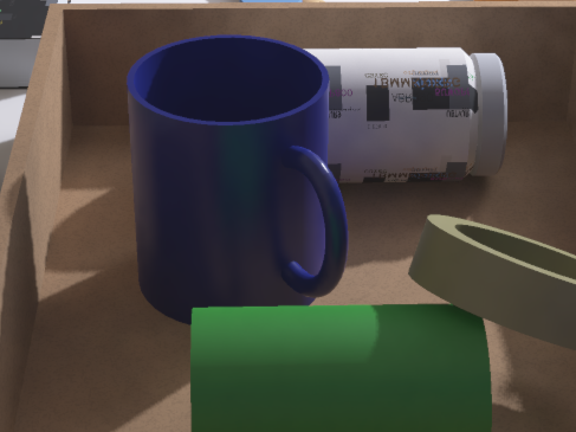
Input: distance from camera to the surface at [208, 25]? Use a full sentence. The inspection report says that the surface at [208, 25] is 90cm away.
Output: The surface at [208, 25] has a depth from the camera of 90cm.
